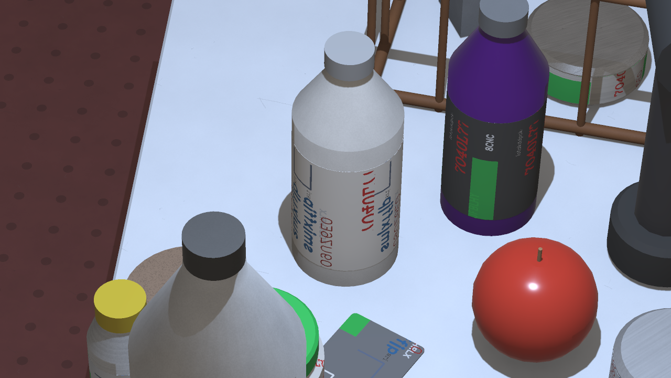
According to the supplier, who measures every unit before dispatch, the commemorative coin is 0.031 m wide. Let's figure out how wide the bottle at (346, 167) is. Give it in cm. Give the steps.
Distance from the camera: about 147.7 cm
Endpoints: (291, 158), (402, 158)
Span in pixels = 402 - 291 = 111 px
Focal length: about 2410 px
Actual span = distance from the camera * span in pixels / focal length = 147.7 * 111 / 2410 = 6.8 cm
